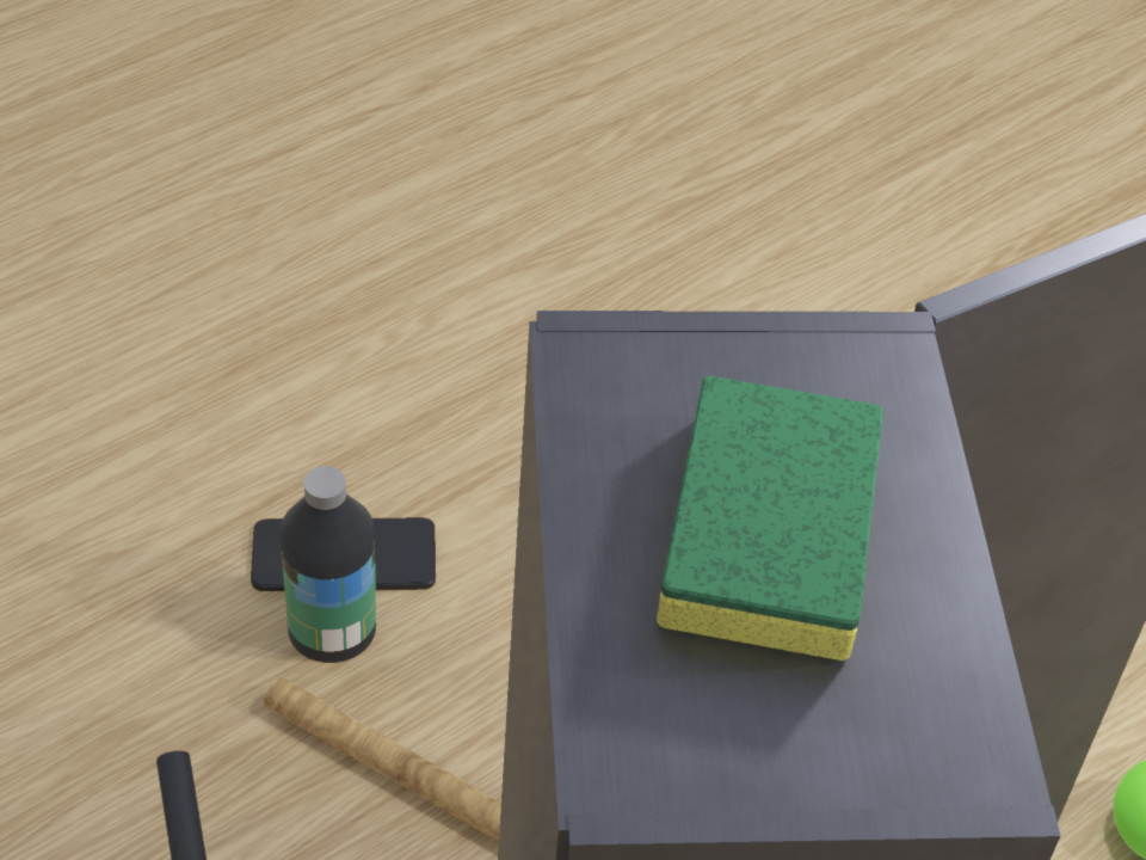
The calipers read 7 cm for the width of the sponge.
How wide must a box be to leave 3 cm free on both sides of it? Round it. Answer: 13 cm
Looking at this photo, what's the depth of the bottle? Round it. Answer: 145 cm
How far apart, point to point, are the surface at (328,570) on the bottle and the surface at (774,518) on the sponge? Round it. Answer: 75 cm
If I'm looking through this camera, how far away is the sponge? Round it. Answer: 74 cm
